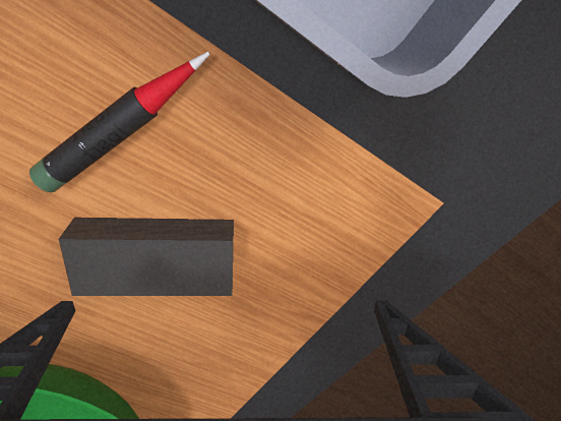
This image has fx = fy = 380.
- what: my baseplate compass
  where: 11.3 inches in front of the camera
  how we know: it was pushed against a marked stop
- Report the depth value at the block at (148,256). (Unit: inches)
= 7.1
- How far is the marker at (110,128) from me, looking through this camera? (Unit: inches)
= 6.1
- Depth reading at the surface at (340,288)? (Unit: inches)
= 9.1
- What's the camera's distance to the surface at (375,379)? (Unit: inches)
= 52.3
